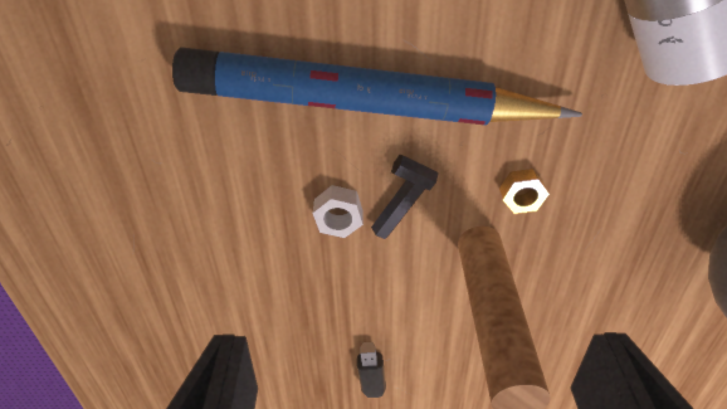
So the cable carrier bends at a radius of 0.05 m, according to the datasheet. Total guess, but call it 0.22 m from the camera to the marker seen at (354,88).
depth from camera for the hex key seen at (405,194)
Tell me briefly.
Estimated at 0.21 m.
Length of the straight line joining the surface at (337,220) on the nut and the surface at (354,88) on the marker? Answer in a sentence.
The distance is about 0.07 m.
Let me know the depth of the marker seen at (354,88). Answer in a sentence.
It's 0.18 m away.
